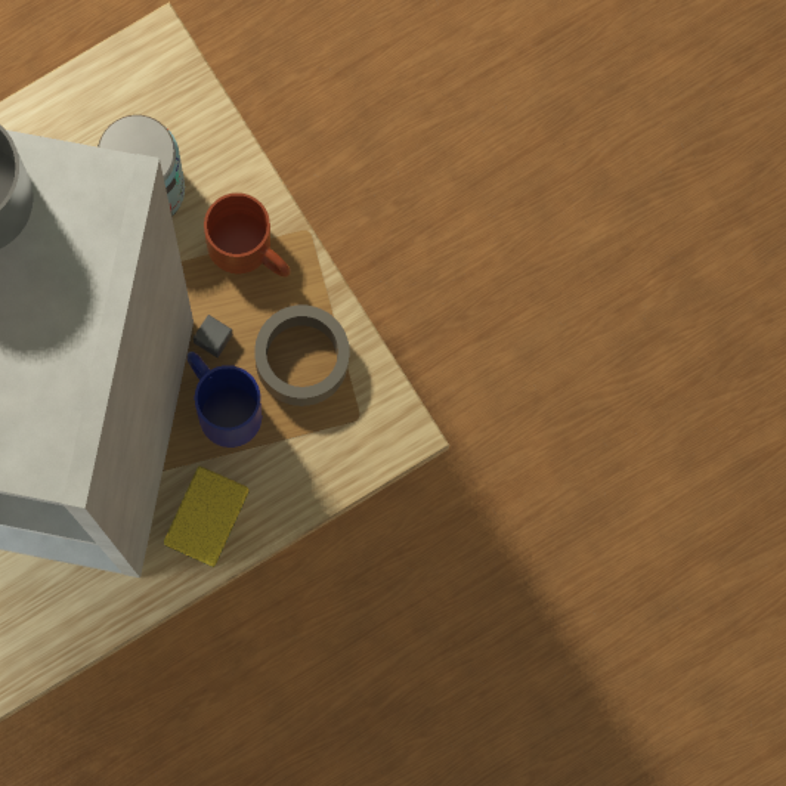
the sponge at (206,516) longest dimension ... 0.09 m.
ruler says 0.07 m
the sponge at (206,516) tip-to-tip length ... 0.07 m.
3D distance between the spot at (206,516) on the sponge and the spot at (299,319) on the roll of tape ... 0.18 m.
